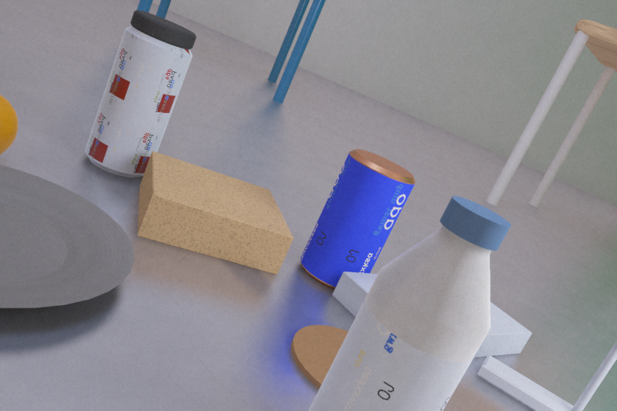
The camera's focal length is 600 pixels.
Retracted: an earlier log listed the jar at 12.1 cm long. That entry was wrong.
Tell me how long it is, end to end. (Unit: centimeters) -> 15.4 cm
